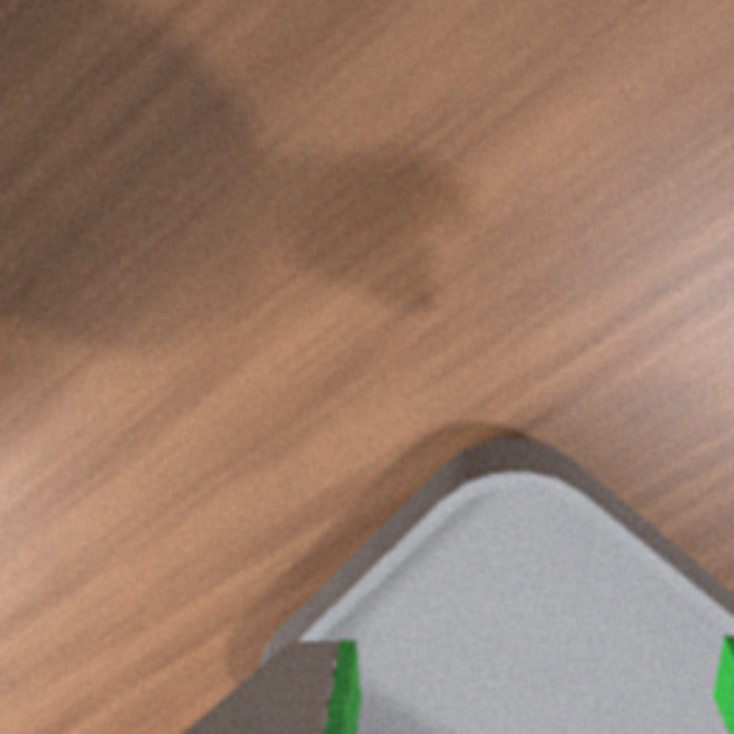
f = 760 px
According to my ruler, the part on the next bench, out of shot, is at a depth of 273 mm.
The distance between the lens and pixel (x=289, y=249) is 178 mm.
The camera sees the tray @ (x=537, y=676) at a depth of 213 mm.
